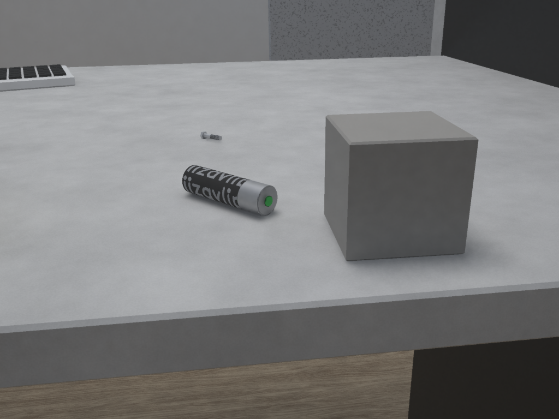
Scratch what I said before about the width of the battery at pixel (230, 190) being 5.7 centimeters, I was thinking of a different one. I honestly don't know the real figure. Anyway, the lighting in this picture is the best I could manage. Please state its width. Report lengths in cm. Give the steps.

Distance ≈ 32.9 cm
Endpoints: (225, 203), (234, 175)
Size in pixels = √((234 - 225)² + (203 - 175)²) = 29 px
Focal length ≈ 550 px
Physical size = distance × size in pixels / focal length = 32.9 × 29 / 550 = 1.7 cm
